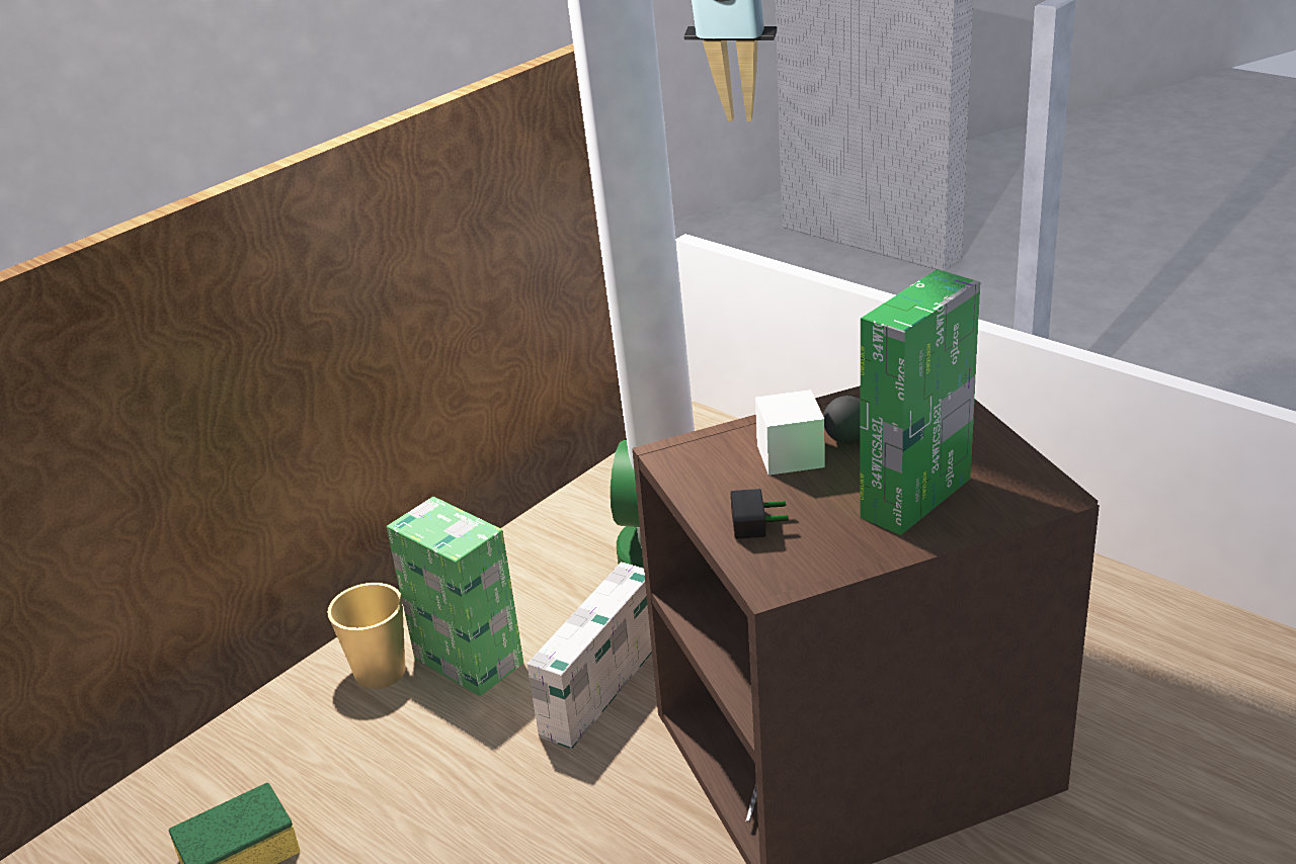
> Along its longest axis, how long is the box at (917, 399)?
0.189 metres.
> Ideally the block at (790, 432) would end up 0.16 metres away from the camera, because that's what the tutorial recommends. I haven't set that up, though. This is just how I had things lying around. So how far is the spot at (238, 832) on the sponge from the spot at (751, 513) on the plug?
0.537 metres.
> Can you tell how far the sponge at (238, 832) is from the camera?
1.241 metres.
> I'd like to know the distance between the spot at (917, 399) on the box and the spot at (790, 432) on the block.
0.141 metres.
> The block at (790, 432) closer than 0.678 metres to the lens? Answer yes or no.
No.
